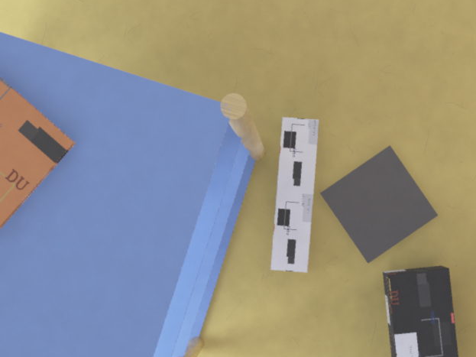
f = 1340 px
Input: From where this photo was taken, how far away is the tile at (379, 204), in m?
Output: 1.63 m
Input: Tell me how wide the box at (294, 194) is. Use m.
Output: 0.04 m
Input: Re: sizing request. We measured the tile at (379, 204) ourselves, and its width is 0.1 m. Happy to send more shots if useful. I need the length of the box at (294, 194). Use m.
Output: 0.18 m
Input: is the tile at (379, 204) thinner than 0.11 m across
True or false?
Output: true
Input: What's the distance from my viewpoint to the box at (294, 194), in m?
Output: 1.54 m
